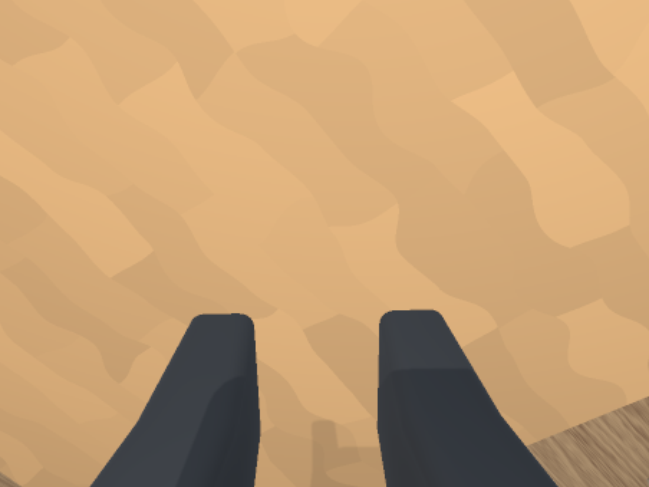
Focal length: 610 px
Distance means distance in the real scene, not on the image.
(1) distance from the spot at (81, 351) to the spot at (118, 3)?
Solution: 175 millimetres
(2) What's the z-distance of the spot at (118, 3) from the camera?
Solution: 211 millimetres
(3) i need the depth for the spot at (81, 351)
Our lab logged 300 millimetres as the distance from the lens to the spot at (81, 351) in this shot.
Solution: 300 millimetres
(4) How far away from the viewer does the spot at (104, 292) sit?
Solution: 278 millimetres
